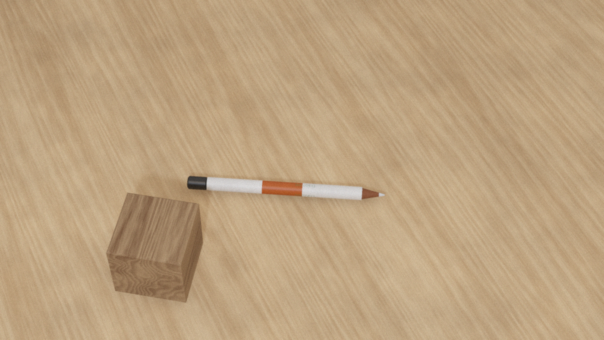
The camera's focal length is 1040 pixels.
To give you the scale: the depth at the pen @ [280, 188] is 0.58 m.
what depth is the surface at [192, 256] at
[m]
approx. 0.54 m
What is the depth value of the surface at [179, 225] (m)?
approx. 0.53 m
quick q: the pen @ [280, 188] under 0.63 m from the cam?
yes
